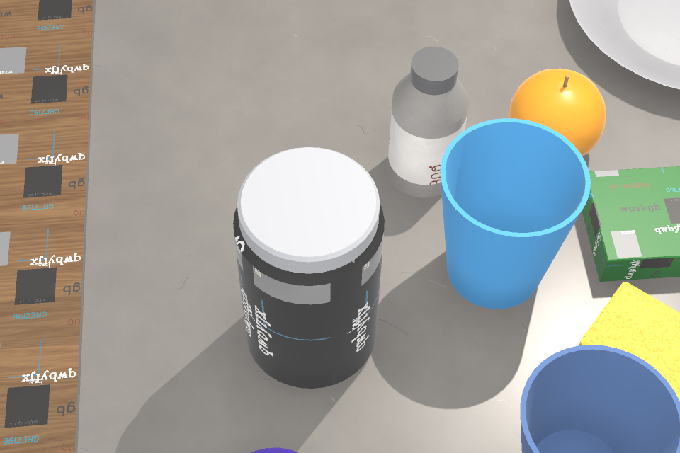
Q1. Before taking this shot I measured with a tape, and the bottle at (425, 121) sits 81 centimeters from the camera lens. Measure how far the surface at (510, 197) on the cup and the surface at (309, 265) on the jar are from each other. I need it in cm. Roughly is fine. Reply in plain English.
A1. Straight-line distance, the surface at (510, 197) on the cup to the surface at (309, 265) on the jar: 23 centimeters.

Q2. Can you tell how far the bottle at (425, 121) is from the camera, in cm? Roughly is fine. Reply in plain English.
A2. The depth at the bottle at (425, 121) is 81 centimeters.

